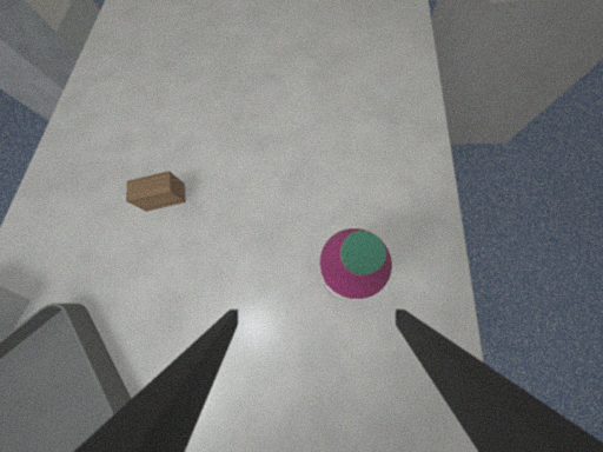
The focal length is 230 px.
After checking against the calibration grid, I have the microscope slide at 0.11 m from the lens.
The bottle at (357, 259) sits 0.16 m from the camera.
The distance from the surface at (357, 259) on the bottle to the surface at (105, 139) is 0.498 m.
